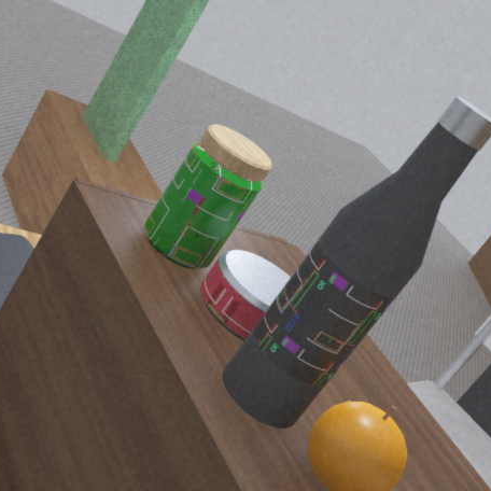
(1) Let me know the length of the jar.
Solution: 113 mm
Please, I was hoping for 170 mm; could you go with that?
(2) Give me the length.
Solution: 113 mm
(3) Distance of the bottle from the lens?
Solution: 481 mm
